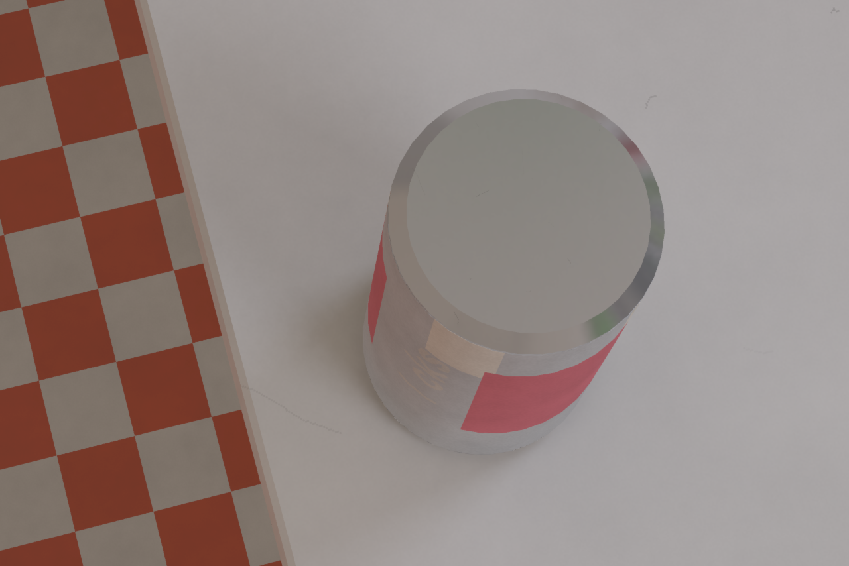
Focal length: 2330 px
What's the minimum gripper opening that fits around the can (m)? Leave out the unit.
0.065
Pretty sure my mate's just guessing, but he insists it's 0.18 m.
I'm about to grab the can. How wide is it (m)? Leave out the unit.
0.065
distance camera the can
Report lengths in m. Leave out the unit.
0.543
